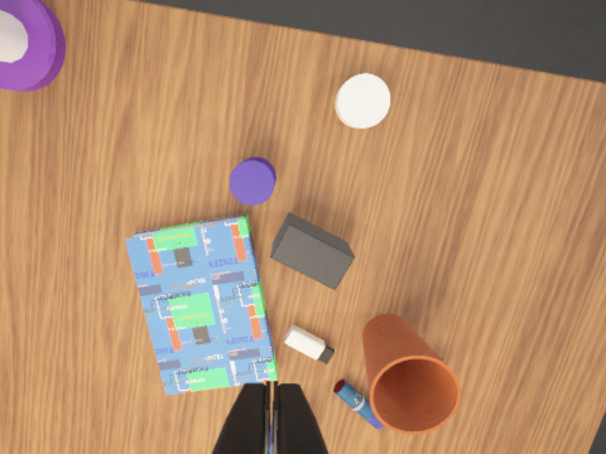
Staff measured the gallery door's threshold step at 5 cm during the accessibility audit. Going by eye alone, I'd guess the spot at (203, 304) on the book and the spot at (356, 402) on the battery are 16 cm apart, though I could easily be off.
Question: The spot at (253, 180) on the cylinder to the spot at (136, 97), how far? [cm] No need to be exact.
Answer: roughly 15 cm

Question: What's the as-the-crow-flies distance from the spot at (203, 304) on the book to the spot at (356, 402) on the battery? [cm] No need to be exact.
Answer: Straight line: 20 cm.

